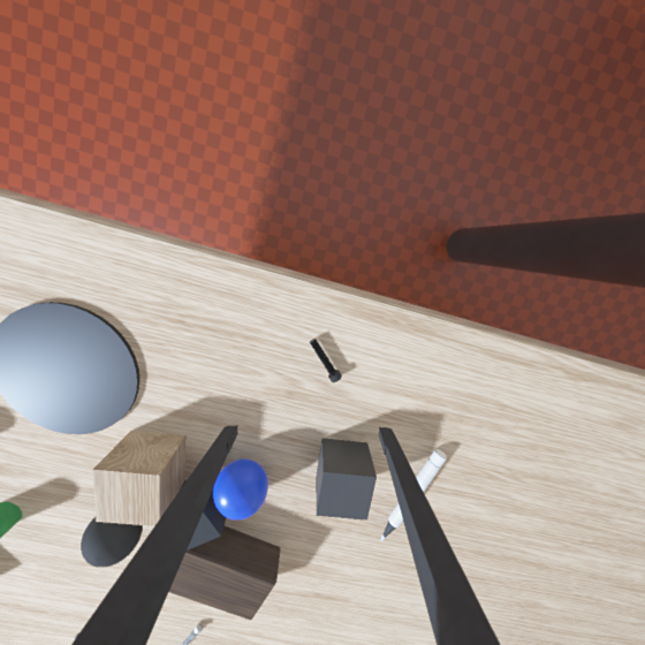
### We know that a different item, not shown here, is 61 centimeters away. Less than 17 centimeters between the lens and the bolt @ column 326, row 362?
No

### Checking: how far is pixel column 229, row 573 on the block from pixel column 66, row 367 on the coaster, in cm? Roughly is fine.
20

